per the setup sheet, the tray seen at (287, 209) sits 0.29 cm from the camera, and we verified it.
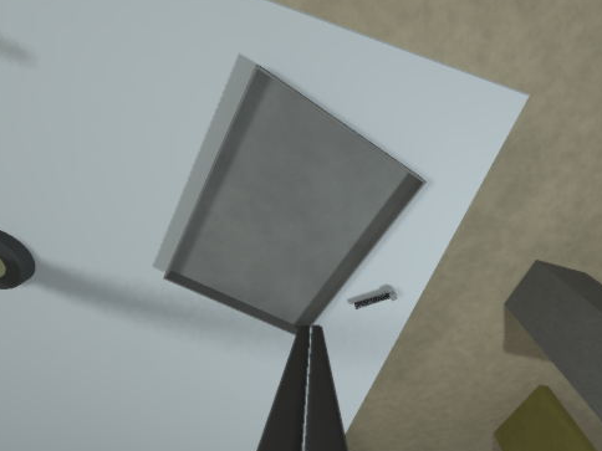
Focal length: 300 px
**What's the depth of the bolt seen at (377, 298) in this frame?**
42.5 cm.

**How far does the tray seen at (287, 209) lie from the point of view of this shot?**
That 0.29 cm doesn't fit this picture. I'd estimate 38.8 cm.

